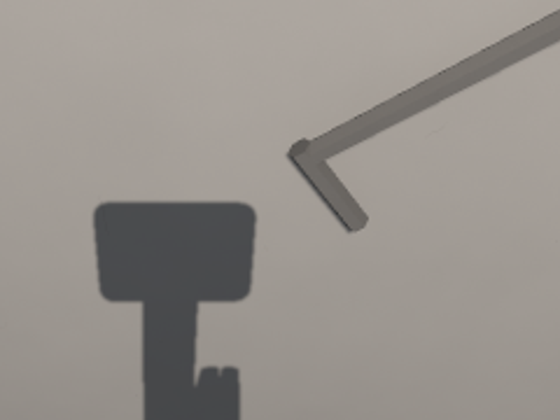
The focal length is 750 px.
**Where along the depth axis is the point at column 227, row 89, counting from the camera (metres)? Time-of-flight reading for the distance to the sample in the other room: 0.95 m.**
0.196

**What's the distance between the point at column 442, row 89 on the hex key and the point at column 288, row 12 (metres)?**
0.042

